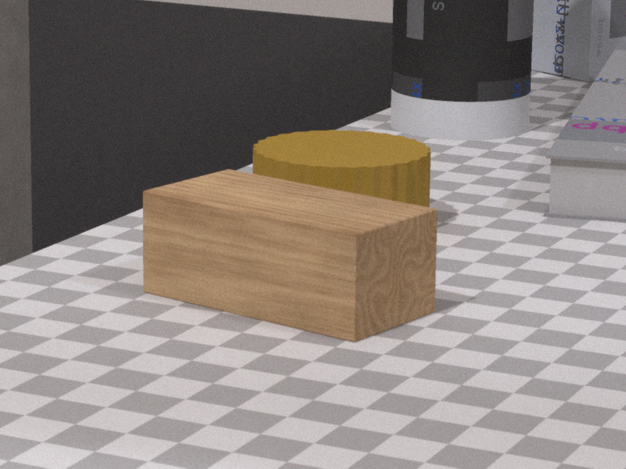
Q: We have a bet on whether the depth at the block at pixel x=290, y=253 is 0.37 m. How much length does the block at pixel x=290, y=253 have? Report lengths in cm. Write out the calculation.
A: Distance ~ 62.2 cm
Endpoints: (143, 227), (435, 283)
Apparent size = sqrt((435 - 143)**2 + (283 - 227)**2) = 297 px
Focal length ~ 2220 px
True size = distance * apparent size / focal length = 62.2 * 297 / 2220 = 8.3 cm
